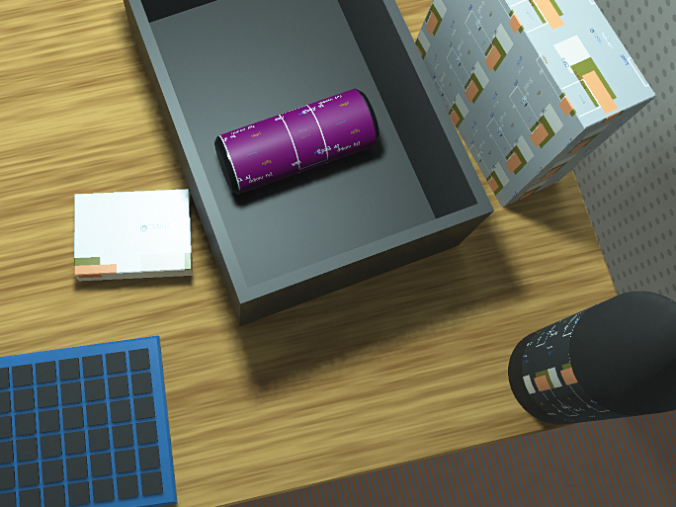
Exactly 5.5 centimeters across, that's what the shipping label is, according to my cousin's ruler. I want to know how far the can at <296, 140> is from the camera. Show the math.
Real size ≈ 5.1 cm
Edge pixels: (288, 112), (307, 169)
Size in the image = √((307 - 288)² + (169 - 112)²) = 60 px
Focal length ≈ 950 px
Depth = focal length × real size / size in the image = 950 × 5.1 / 60 = 80.8 cm
